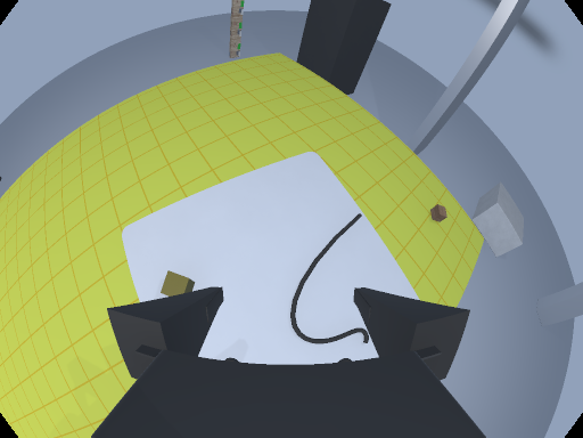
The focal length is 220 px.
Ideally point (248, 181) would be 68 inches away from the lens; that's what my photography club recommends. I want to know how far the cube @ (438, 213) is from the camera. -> Approx. 12.5 inches.
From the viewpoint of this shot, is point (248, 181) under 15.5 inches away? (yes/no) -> Yes.
